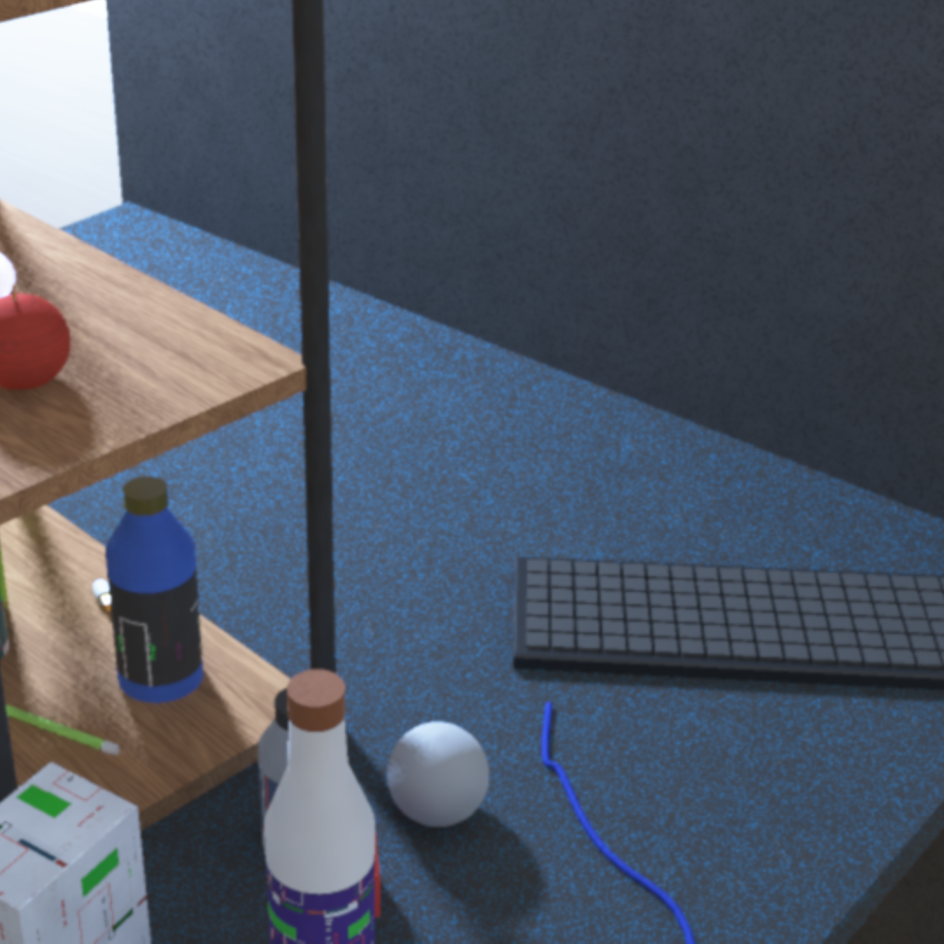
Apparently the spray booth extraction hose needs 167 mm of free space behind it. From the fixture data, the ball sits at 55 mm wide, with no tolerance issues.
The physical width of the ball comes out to 55 mm.
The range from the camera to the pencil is 988 mm.
